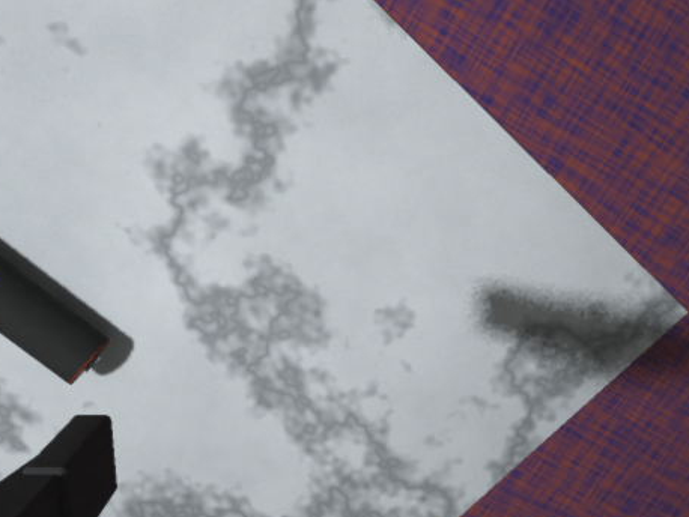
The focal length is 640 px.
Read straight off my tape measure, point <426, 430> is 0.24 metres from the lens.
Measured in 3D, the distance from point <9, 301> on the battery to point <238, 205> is 0.08 metres.
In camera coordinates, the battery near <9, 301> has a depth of 0.22 metres.
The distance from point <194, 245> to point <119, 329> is 0.04 metres.
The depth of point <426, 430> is 0.24 metres.
